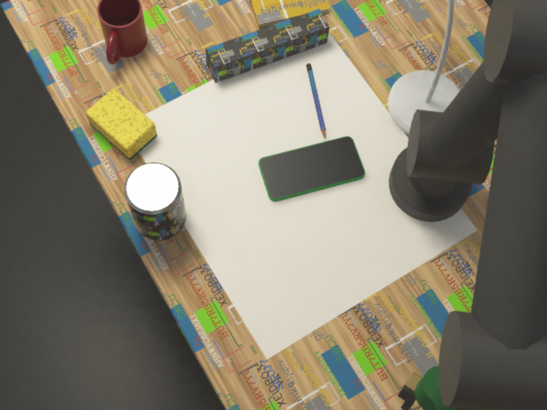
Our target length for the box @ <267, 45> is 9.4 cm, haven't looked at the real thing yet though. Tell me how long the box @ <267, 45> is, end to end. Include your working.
Depth ≈ 121.0 cm
Opposite edges: (208, 66), (327, 24)
Size in pixels = √((327 - 208)² + (66 - 24)²) = 126 px
Focal length ≈ 800 px
Actual size = depth × size in pixels / focal length = 121.0 × 126 / 800 = 19.1 cm
